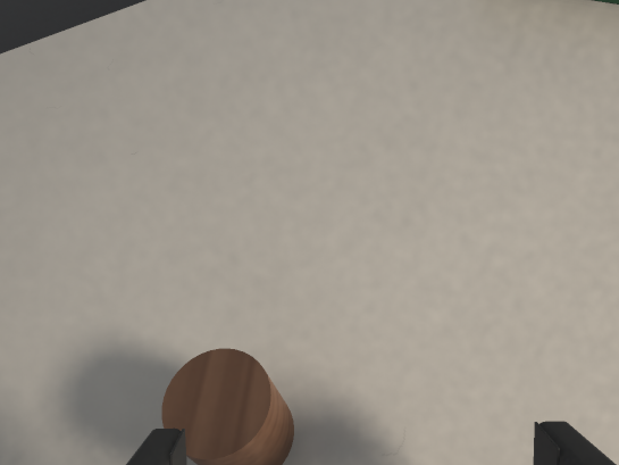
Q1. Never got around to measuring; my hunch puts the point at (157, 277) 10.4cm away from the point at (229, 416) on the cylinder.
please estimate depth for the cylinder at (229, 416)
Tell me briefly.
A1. The cylinder at (229, 416) sits about 17.3cm away.

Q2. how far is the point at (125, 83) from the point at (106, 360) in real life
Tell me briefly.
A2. Approximately 17.1cm.

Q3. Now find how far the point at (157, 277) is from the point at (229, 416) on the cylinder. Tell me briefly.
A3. Around 9.3cm.

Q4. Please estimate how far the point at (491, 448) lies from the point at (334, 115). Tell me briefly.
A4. It's about 16.5cm.

